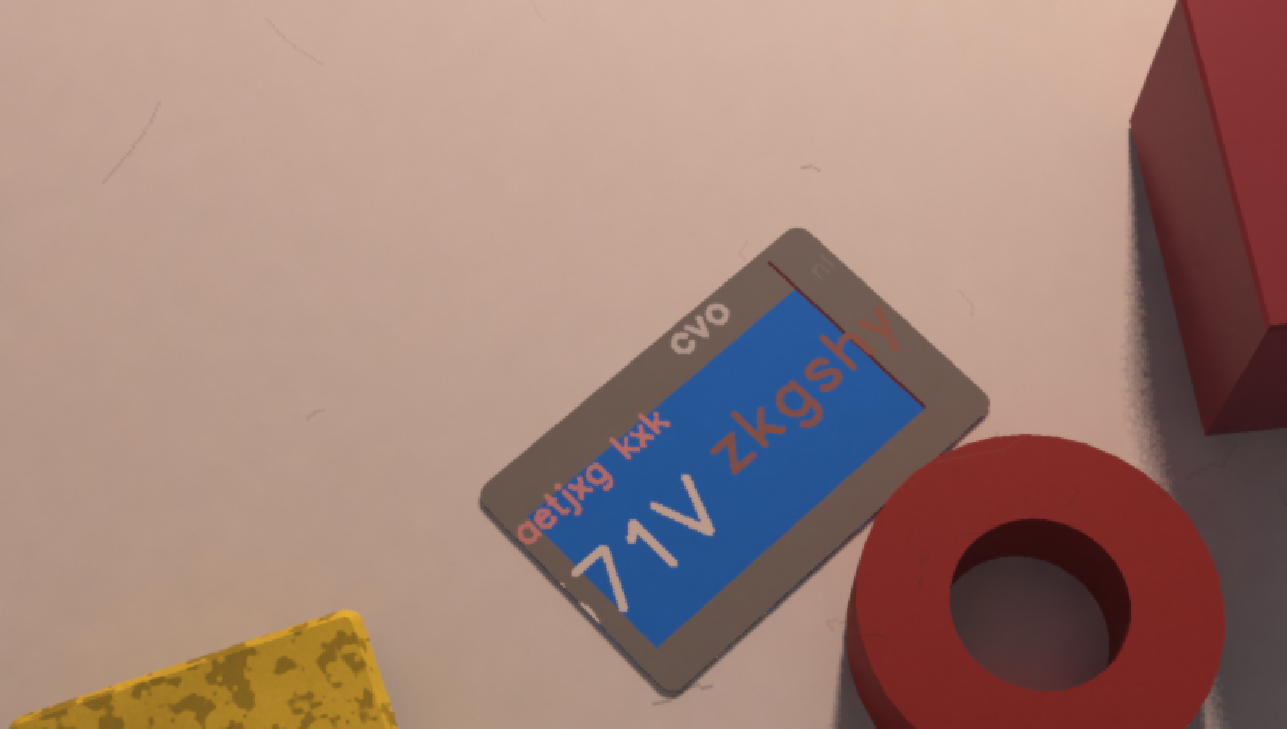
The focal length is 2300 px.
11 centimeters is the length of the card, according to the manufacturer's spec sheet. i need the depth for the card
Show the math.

True size ≈ 11.0 cm (given)
Edges: (572, 596), (892, 307)
Apparent size = √((892 - 572)² + (596 - 307)²) = 431 px
Distance = focal length × true size / apparent size = 2300 × 11.0 / 431 = 58.7 cm
